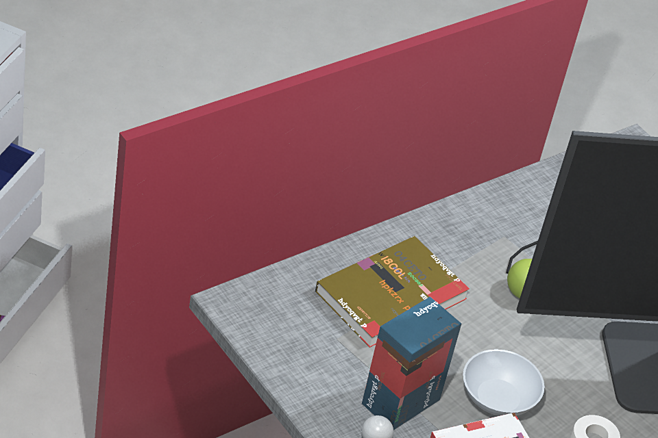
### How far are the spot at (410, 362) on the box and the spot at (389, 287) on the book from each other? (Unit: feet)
0.9 ft or so.

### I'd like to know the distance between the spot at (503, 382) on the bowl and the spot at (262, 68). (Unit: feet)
Just about 5.4 ft.

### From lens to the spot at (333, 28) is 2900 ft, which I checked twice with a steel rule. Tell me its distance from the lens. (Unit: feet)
Roughly 13.6 ft. The 2900 ft figure must have the wrong number or unit.

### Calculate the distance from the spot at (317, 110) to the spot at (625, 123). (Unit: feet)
Approximately 4.8 ft.

